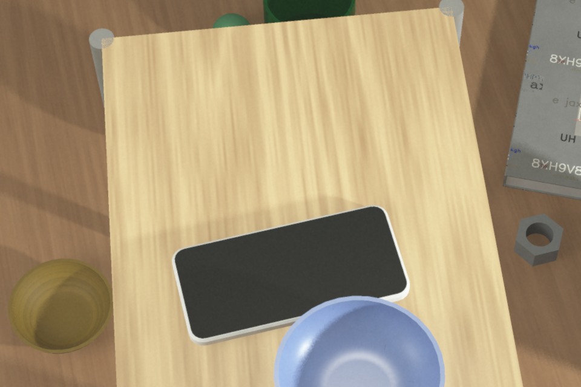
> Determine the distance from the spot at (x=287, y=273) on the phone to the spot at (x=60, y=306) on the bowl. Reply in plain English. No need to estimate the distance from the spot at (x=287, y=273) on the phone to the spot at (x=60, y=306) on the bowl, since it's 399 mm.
The segment joining the spot at (x=287, y=273) on the phone and the spot at (x=60, y=306) on the bowl has a length of 399 mm.
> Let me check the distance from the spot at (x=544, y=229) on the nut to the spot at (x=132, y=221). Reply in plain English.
The straight-line distance between the spot at (x=544, y=229) on the nut and the spot at (x=132, y=221) is 472 mm.
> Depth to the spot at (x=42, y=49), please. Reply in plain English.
The spot at (x=42, y=49) is at a depth of 1522 mm.
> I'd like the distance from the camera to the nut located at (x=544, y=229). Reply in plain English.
Along the camera's viewing axis, the nut located at (x=544, y=229) is 1396 mm out.
